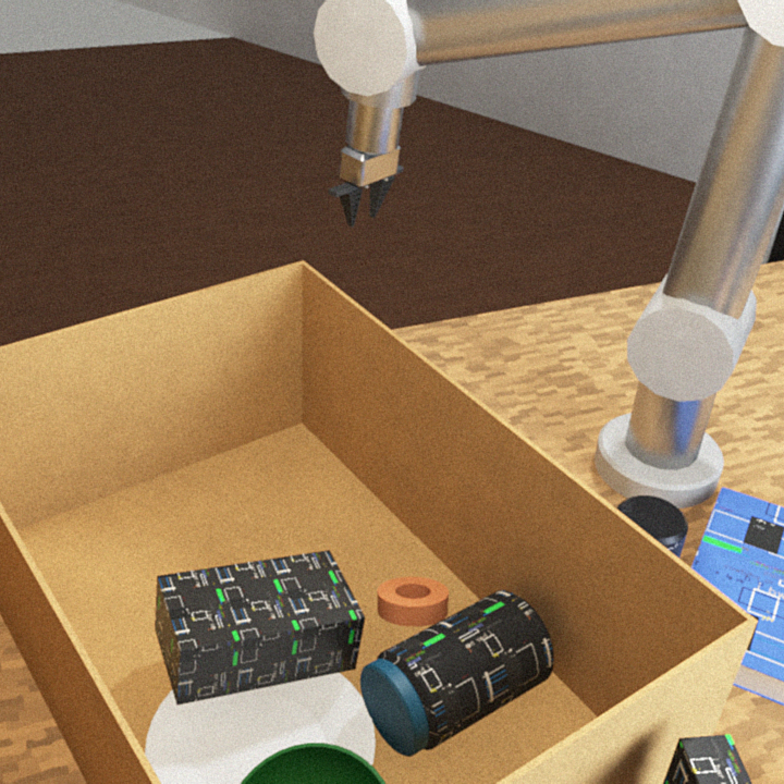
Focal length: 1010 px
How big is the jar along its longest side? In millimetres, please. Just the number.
165
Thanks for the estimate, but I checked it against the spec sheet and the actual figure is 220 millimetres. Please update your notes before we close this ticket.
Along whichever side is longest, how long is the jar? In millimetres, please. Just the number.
220
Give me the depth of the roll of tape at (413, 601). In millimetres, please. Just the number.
1167
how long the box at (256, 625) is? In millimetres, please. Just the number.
231
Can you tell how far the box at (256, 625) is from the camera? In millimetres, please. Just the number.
1116
